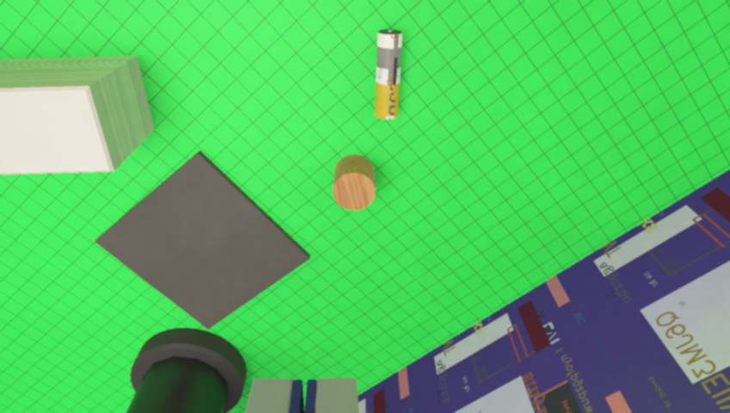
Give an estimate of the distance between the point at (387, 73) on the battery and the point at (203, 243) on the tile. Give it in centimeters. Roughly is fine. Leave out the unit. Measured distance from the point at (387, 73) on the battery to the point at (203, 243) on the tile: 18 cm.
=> 18
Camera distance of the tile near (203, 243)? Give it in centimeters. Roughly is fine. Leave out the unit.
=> 37
